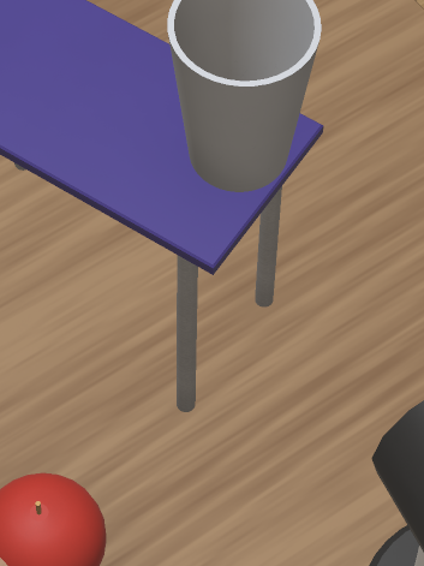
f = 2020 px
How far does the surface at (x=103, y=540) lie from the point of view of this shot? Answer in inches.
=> Seen from the camera, the surface at (x=103, y=540) lies at a depth of 40 in.
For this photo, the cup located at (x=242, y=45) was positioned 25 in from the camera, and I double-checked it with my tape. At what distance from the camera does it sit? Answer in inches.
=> The camera sees the cup located at (x=242, y=45) at a depth of 25 in.
